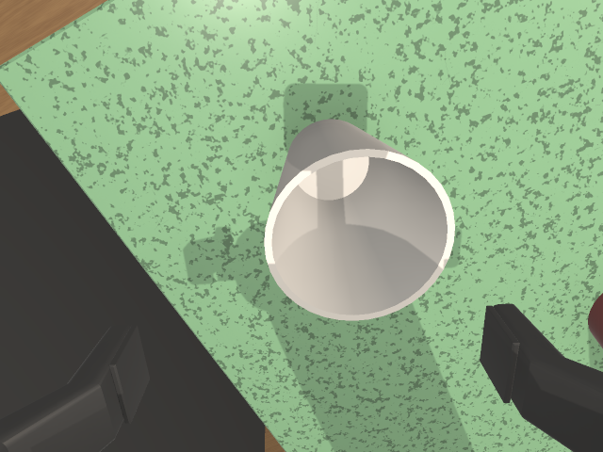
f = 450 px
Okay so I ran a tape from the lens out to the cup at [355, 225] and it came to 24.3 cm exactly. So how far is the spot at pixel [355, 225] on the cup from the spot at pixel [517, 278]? about 14.2 cm
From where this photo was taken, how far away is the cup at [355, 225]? 24.3 cm
